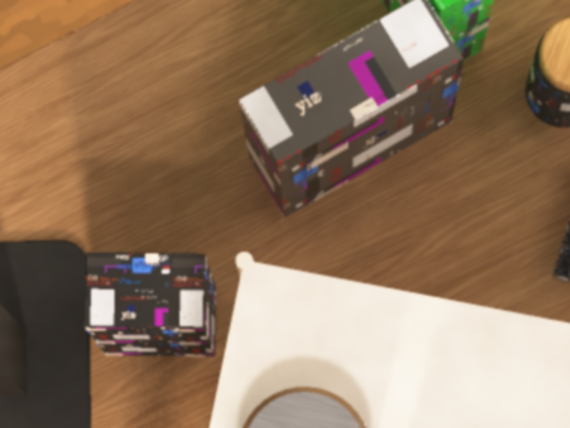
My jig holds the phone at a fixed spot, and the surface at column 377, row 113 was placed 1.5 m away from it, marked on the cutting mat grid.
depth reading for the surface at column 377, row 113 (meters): 1.5
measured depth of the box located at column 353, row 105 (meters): 1.49
